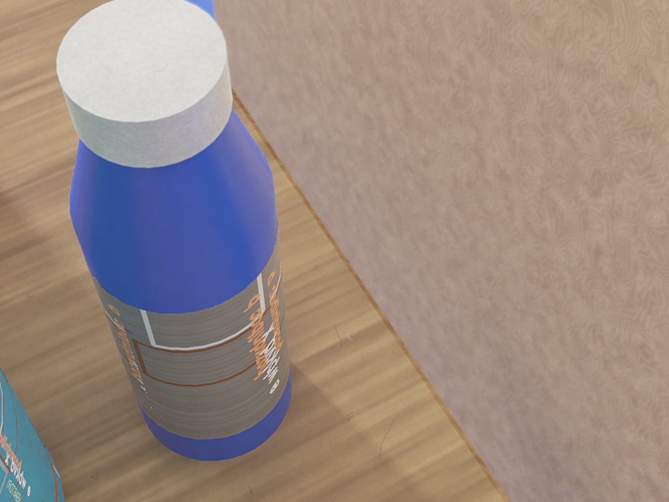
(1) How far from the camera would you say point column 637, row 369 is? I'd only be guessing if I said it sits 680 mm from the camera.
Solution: Looks like 722 mm.
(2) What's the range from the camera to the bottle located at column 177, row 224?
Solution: 213 mm, roughly.
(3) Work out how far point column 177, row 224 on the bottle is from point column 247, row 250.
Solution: That's roughly 19 mm.
